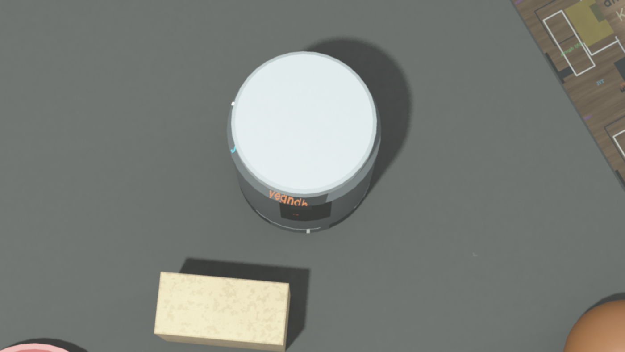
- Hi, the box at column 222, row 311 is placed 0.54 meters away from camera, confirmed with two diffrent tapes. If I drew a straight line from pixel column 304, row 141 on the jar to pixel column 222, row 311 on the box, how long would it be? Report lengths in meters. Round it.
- 0.08 meters
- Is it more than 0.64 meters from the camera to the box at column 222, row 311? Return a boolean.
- false
